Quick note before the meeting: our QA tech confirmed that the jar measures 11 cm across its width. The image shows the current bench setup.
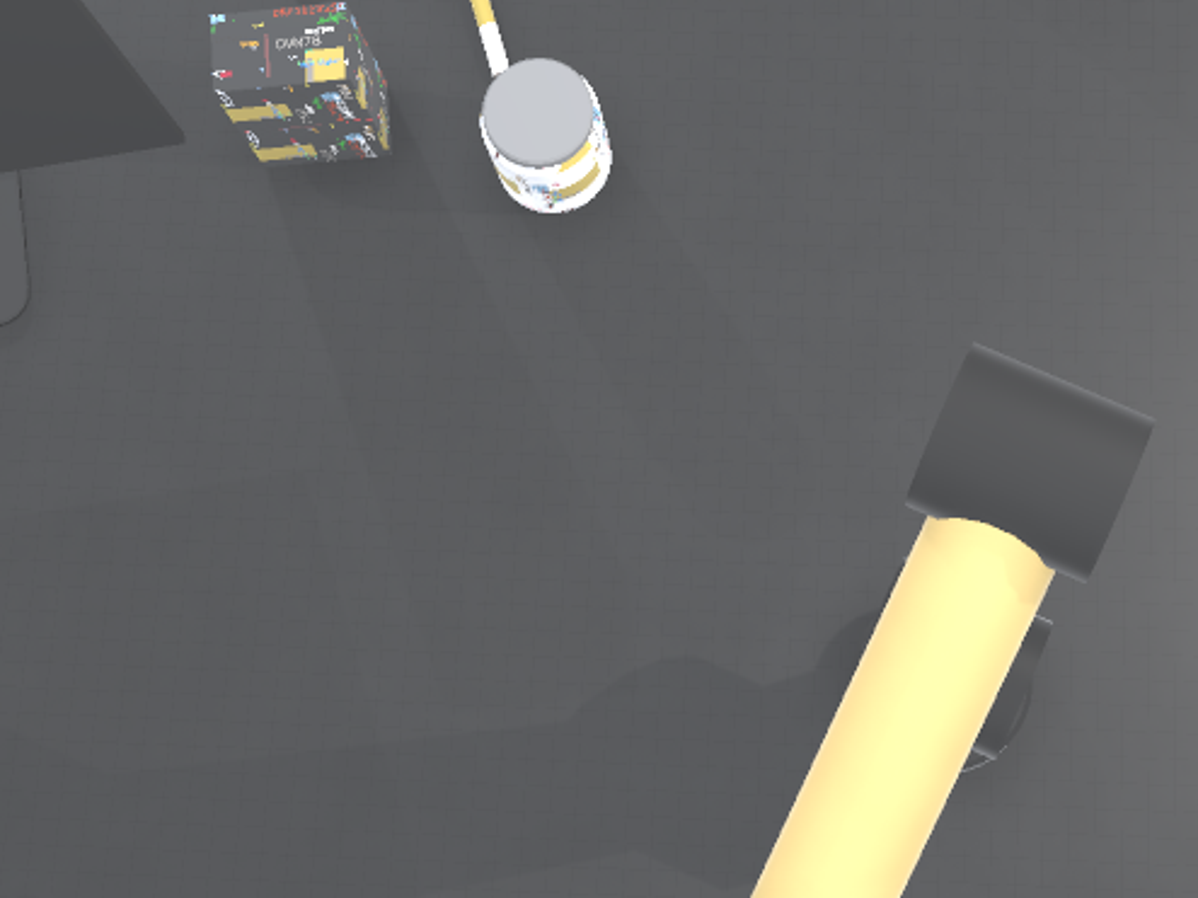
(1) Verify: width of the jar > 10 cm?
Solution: Yes.
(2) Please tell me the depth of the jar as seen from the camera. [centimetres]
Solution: About 245 cm.
